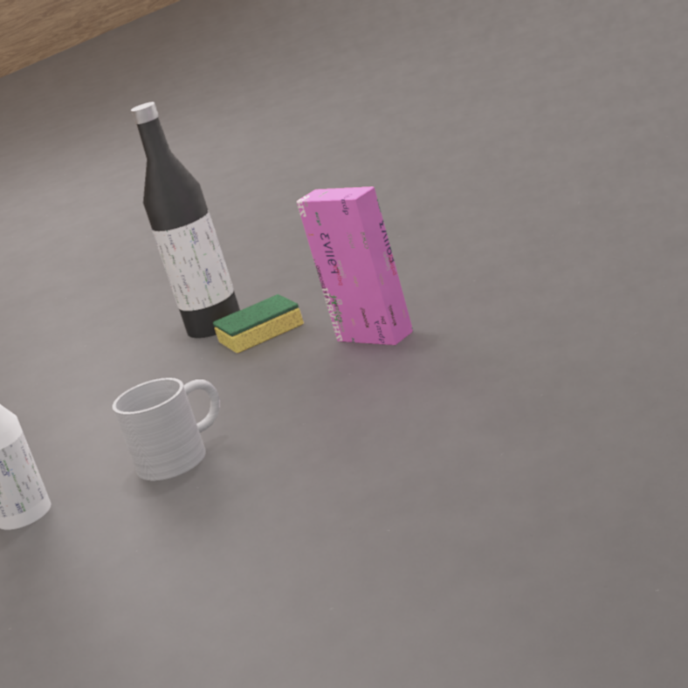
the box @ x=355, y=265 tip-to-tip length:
0.18 meters
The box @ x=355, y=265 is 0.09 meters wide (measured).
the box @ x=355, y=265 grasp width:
0.09 meters
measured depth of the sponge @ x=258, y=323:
1.53 meters
